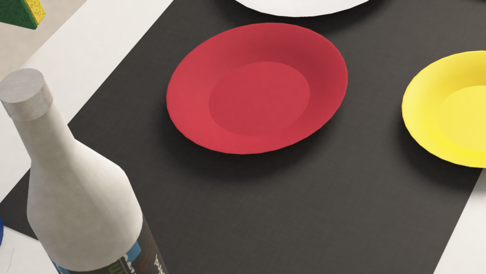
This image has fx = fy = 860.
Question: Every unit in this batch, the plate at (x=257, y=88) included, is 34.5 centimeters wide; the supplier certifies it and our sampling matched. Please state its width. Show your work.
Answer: Real span = 34.5 cm (given)
So the width is 34.5 cm.
